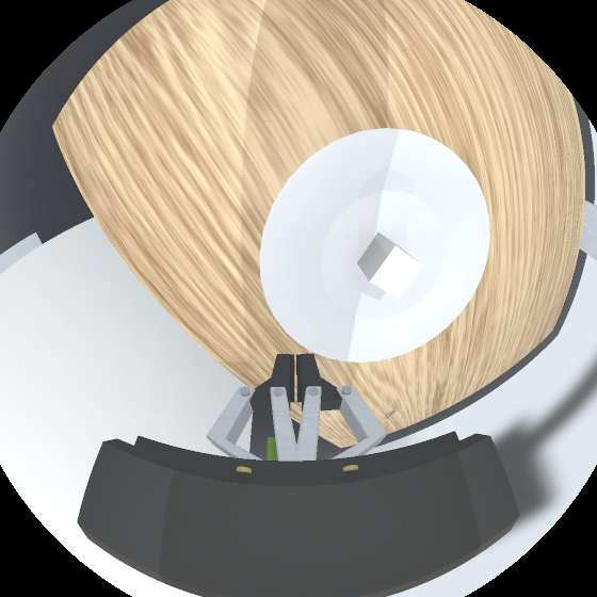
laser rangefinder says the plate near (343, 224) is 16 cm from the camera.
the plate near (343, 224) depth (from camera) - 16 cm.
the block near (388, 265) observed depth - 14.5 cm.
